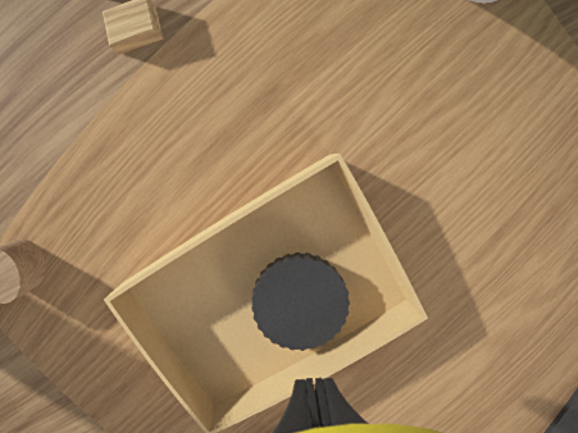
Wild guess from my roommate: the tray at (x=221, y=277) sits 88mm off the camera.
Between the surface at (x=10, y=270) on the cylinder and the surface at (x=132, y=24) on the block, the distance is 132mm.
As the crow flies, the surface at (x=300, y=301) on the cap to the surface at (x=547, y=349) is 169mm.
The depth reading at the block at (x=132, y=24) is 171mm.
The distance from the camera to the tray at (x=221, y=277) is 202mm.
